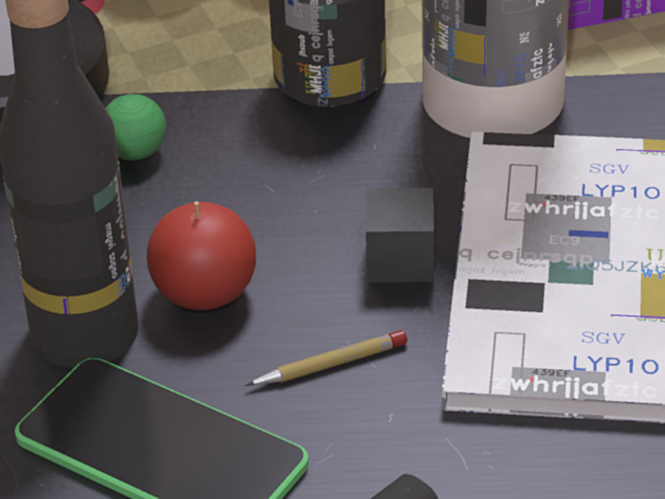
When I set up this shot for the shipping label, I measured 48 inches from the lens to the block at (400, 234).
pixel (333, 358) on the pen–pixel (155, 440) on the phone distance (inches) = 4
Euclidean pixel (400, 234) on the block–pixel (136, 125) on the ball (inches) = 7
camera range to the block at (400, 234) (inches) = 48
